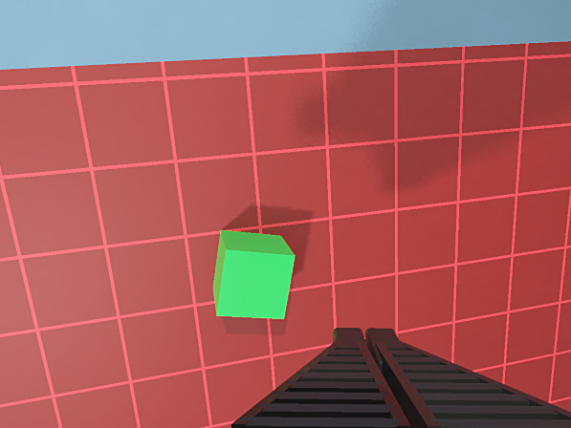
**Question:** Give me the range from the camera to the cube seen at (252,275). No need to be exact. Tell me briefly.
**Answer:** Maybe 0.18 meters.

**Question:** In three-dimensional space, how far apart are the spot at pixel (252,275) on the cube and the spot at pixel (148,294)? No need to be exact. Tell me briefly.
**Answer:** Close to 0.05 meters.

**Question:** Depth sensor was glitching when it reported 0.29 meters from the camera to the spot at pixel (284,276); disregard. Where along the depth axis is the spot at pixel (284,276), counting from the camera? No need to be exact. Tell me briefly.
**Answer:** That's 0.18 meters.

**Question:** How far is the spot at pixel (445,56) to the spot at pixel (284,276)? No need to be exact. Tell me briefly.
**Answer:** My estimate is 0.12 meters.

